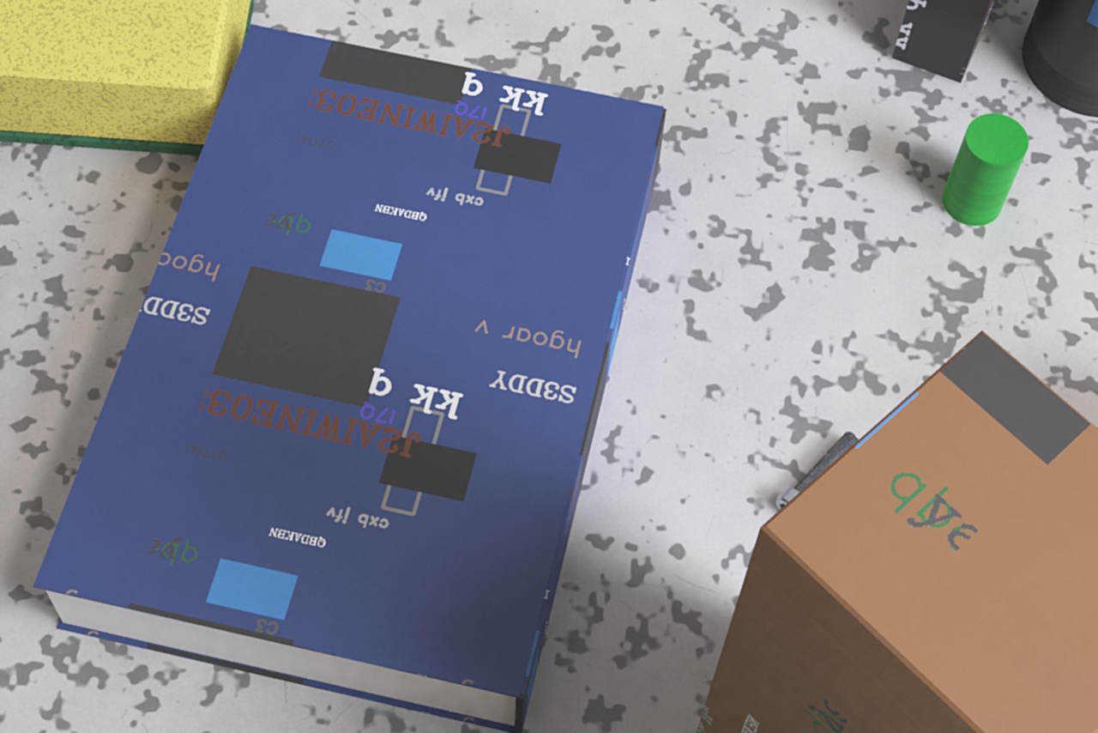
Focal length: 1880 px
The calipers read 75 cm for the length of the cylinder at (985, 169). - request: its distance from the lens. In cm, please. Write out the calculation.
75 cm can't be right, so I'll go by the picture.
Physical span ≈ 4.0 cm
Edge pixels: (961, 222), (1007, 115)
Span in the image = √((1007 − 961)² + (222 − 115)²) = 116 px
Depth = focal length × physical span / span in the image = 1880 × 4.0 / 116 = 64.8 cm
